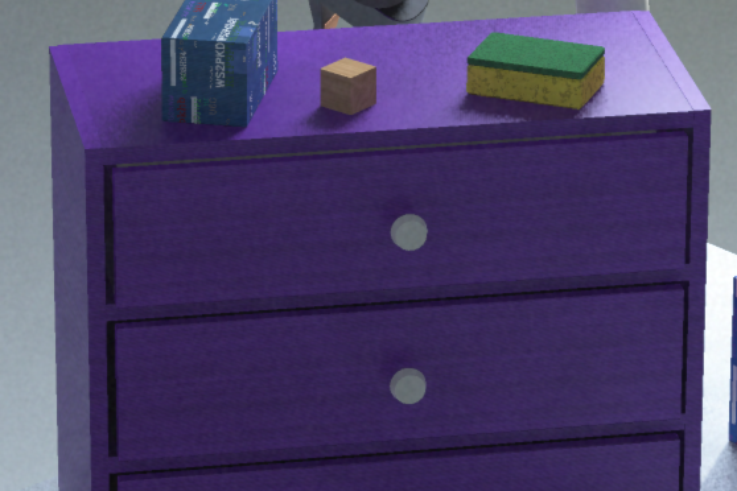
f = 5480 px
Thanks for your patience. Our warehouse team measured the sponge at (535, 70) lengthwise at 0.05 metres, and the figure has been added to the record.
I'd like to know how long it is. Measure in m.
0.05m.
